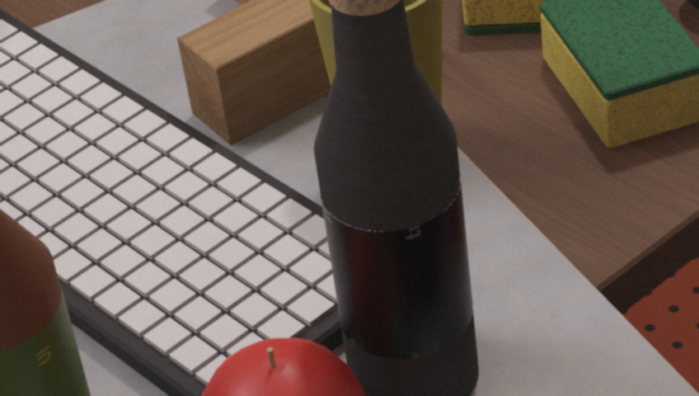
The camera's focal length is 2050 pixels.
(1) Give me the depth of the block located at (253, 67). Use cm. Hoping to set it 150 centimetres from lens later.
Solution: 106.7 centimeters
